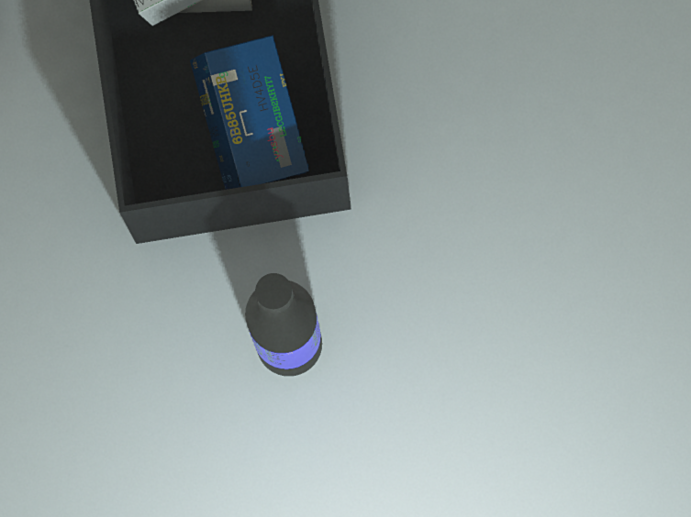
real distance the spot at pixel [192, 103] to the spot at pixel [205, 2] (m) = 0.1
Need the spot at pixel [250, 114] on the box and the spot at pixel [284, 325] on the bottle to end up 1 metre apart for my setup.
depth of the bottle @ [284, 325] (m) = 1.9
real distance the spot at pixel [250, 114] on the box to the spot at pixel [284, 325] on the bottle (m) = 0.2
